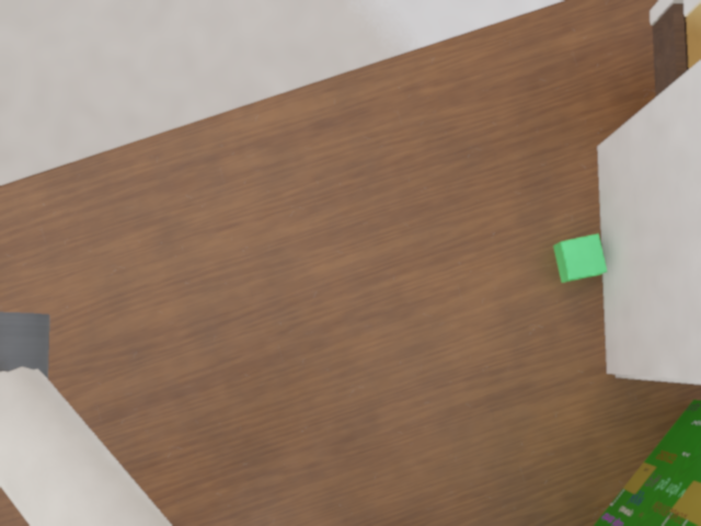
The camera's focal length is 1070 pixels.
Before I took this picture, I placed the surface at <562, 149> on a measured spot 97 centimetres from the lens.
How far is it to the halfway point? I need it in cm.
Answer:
48.5 centimetres
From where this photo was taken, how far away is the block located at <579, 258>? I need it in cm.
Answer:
92.7 centimetres
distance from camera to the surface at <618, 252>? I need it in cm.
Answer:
90.4 centimetres
